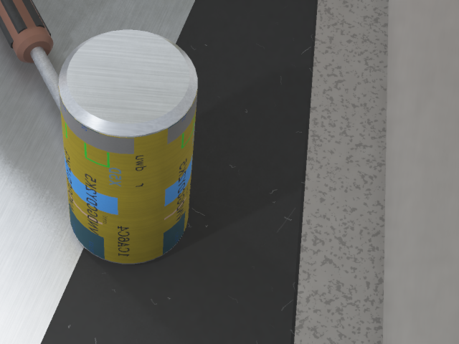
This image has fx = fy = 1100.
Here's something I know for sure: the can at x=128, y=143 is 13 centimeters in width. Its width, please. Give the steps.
True size ≈ 13.0 cm (as stated)
No estimate is needed, so the answer is 13.0 cm.
